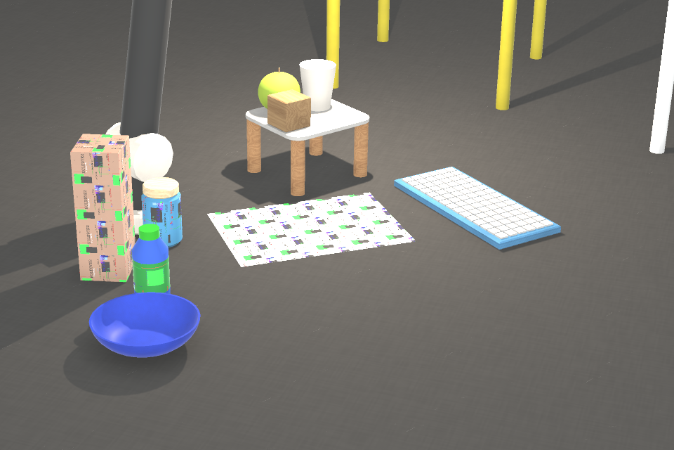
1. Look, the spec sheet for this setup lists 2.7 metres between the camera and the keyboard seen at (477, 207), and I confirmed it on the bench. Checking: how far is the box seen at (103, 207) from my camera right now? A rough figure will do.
2.3 metres
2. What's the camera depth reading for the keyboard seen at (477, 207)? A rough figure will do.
2.7 metres
